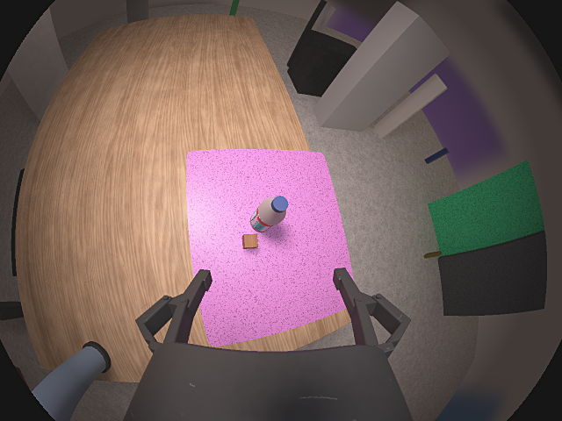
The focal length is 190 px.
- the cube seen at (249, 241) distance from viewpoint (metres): 0.44
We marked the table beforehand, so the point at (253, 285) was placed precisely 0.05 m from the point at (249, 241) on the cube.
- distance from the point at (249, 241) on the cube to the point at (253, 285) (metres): 0.05
